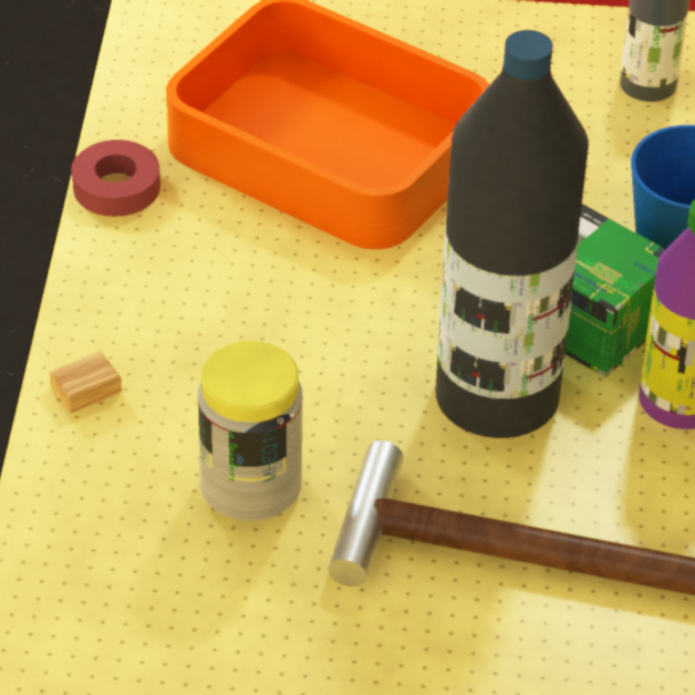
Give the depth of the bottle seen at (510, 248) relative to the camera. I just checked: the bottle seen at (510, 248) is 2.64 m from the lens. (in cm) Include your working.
Distance from the camera = 264.0 cm, as given
Answer: 264.0 cm
